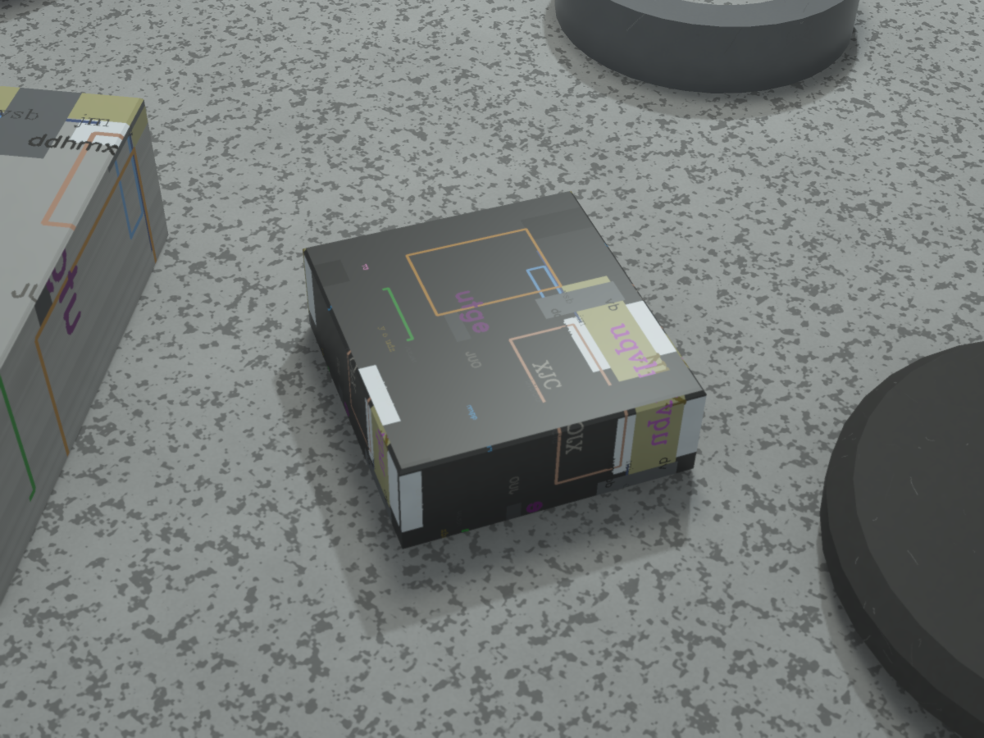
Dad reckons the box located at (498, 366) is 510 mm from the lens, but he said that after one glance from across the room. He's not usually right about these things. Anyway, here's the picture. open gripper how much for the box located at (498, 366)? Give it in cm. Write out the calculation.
Distance from the camera: about 33.7 cm
Edge pixels: (342, 401), (653, 315)
Apparent size = sqrt((653 - 342)^2 + (401 - 315)^2) = 323 px
Focal length: about 1420 px
Actual size = distance from the camera * apparent size / focal length = 33.7 * 323 / 1420 = 7.7 cm
